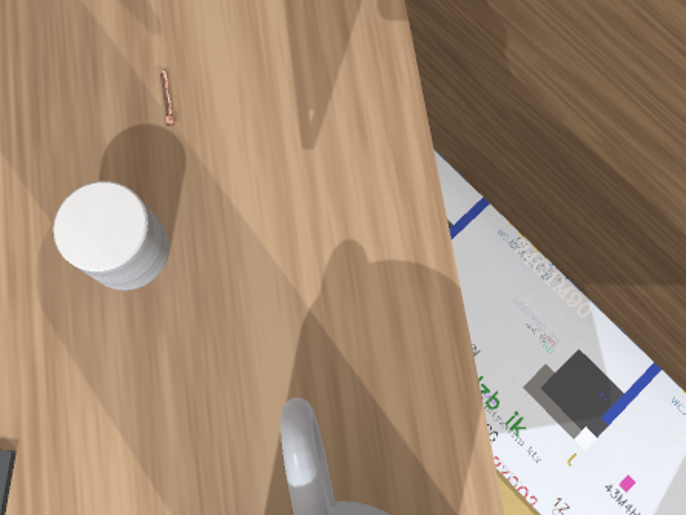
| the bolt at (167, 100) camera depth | 14 inches |
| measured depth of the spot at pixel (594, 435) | 40 inches |
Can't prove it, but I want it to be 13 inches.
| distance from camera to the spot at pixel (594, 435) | 40 inches |
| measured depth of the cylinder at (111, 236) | 12 inches |
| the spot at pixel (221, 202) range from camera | 13 inches |
